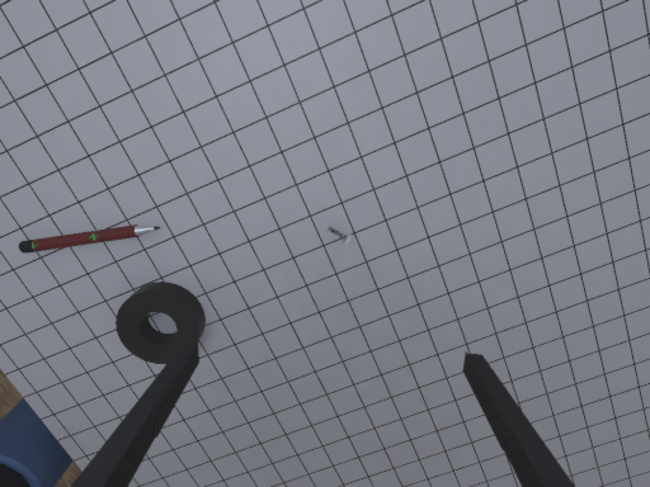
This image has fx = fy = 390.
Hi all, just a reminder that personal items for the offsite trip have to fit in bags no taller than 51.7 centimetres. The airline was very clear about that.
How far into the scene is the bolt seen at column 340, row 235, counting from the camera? 32.1 centimetres
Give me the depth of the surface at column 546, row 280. 34.3 centimetres
